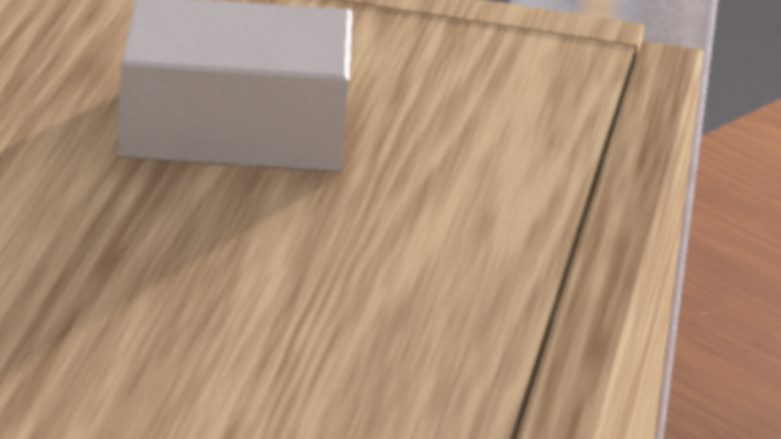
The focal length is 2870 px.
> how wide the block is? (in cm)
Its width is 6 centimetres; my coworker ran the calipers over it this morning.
6 centimetres
